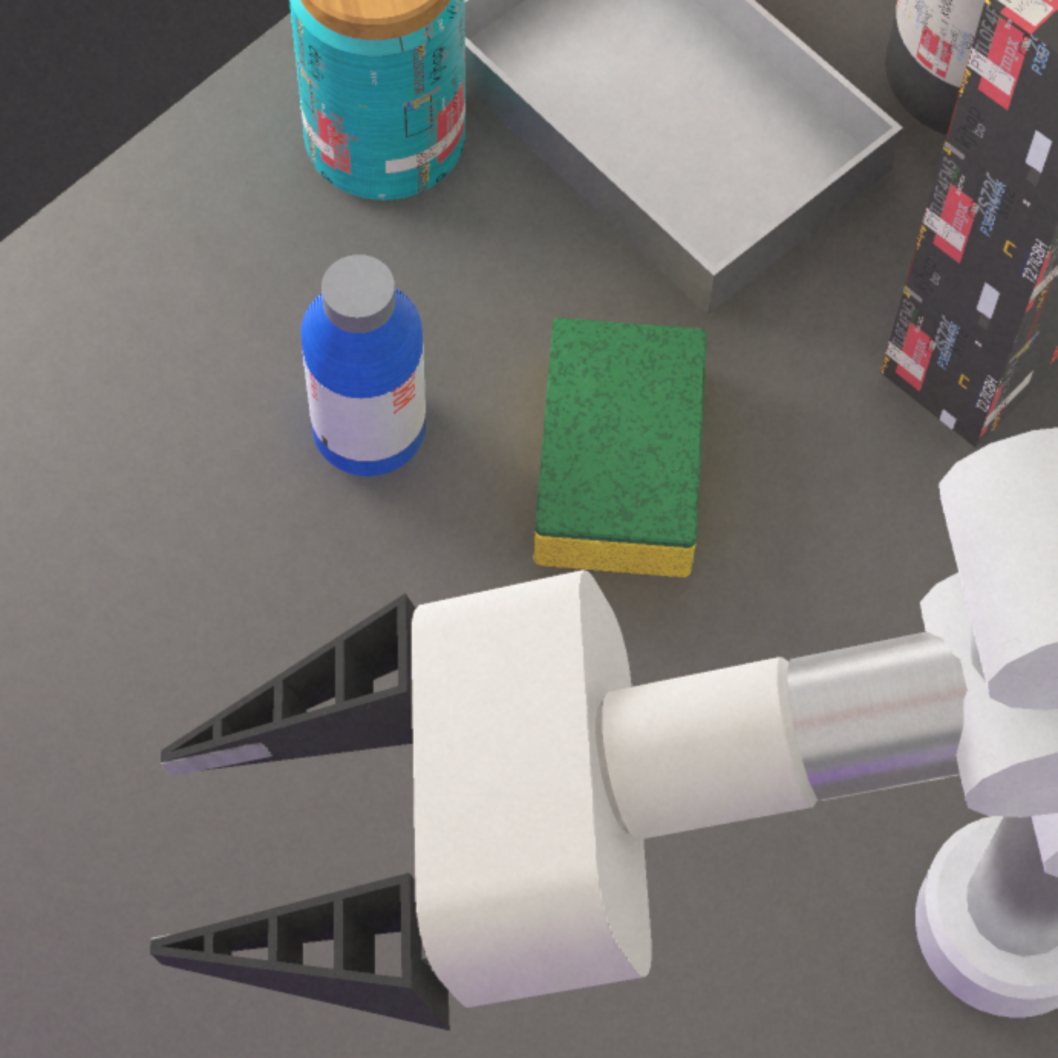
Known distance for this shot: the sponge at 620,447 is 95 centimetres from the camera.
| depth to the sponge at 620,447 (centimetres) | 95 |
